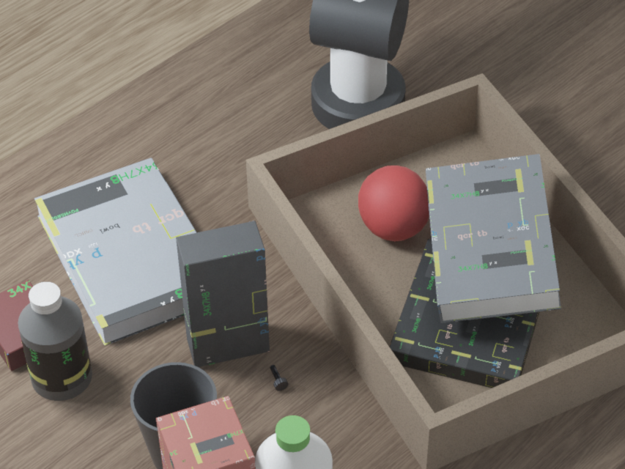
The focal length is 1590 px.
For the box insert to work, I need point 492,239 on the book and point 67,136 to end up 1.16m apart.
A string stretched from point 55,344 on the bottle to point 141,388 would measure 0.1m.
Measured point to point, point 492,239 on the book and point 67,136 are 0.54m apart.
